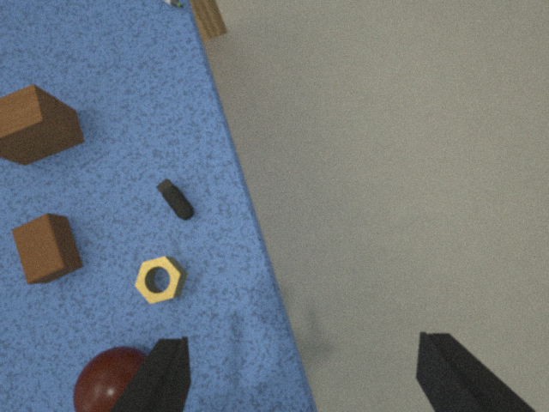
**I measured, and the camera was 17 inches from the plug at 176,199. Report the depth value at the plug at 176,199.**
17 inches.

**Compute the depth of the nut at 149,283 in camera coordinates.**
16.9 inches.

